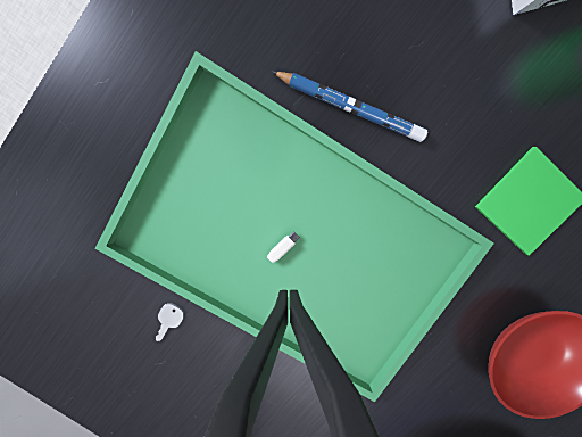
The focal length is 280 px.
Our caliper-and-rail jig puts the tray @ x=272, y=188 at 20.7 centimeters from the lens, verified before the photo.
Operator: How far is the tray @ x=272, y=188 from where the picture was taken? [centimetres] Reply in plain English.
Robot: I'll go with the given 20.7 centimeters.
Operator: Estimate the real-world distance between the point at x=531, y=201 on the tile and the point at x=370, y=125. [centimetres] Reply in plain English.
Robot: Straight line: 13.7 centimeters.
